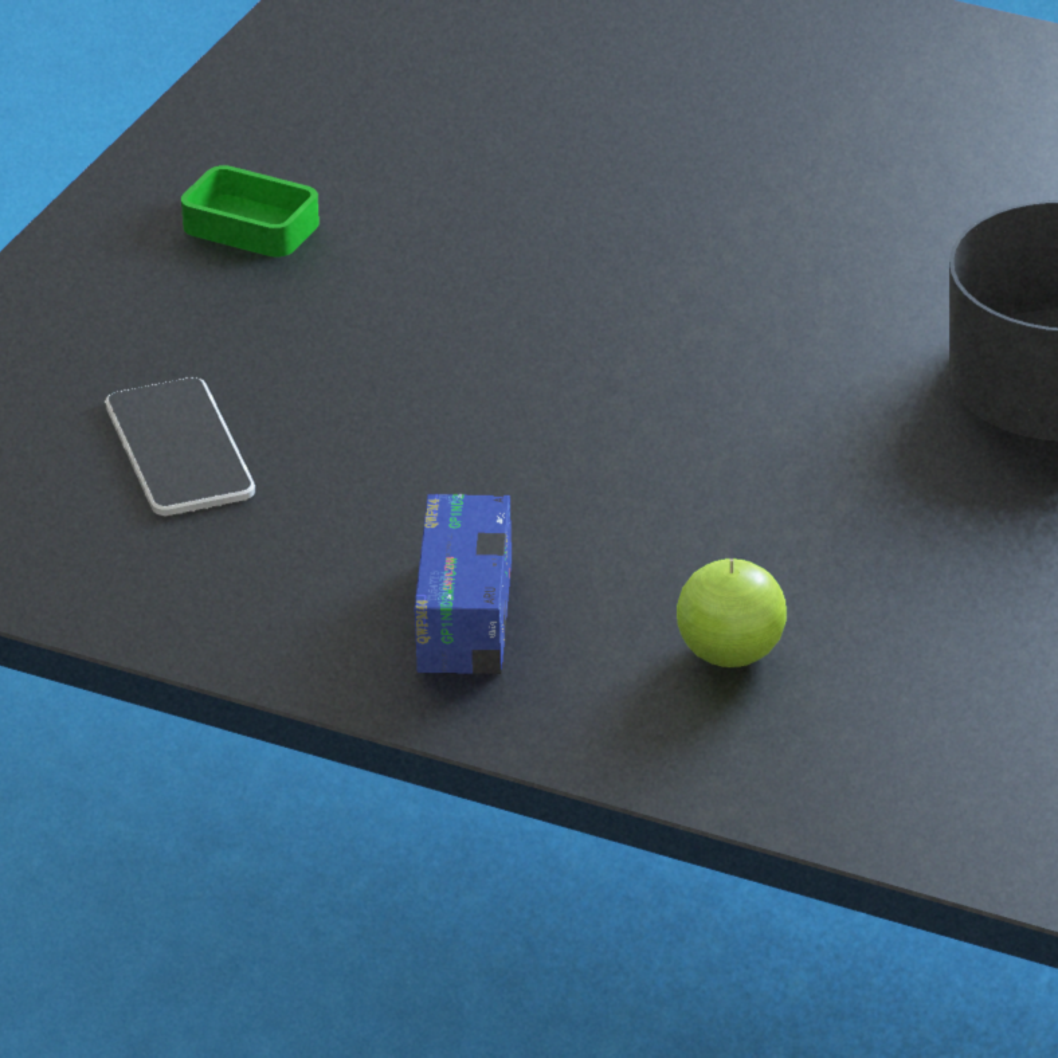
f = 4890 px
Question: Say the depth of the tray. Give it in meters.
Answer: About 3.67 meters

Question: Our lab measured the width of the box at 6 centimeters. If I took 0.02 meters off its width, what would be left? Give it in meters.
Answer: 0.04 meters

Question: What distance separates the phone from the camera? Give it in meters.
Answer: About 3.46 meters

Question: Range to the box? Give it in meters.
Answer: About 3.26 meters

